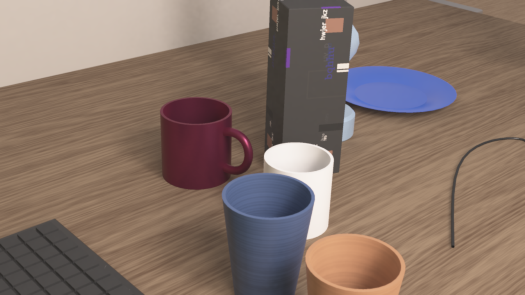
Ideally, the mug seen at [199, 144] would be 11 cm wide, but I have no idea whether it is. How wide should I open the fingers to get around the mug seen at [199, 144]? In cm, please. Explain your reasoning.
Depth ≈ 77.5 cm
Edges: (161, 144), (249, 141)
Size in the image = √((249 - 161)² + (144 - 141)²) = 88 px
Focal length ≈ 690 px
Actual size = depth × size in the image / focal length = 77.5 × 88 / 690 = 9.9 cm
